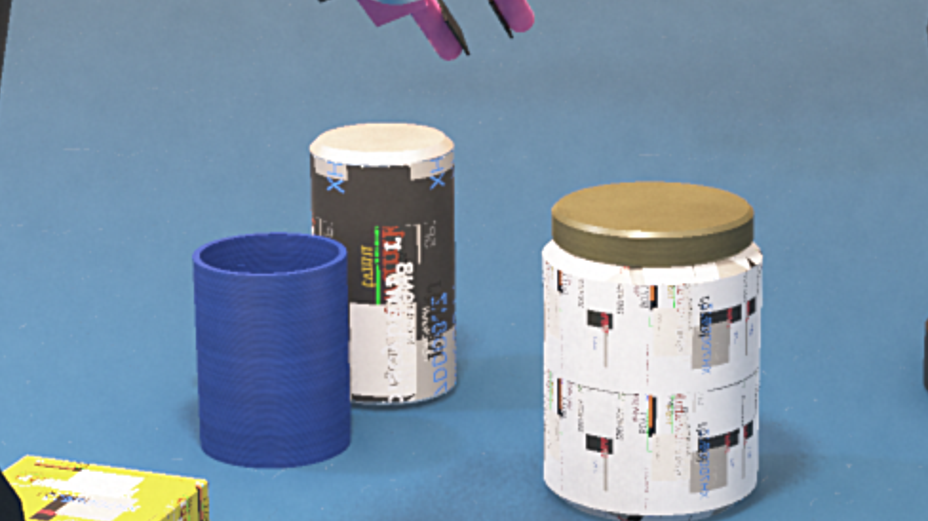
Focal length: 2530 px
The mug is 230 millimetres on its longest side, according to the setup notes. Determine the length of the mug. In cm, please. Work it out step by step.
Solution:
Actual size = 23.0 cm (as stated)
Answer: 23.0 cm
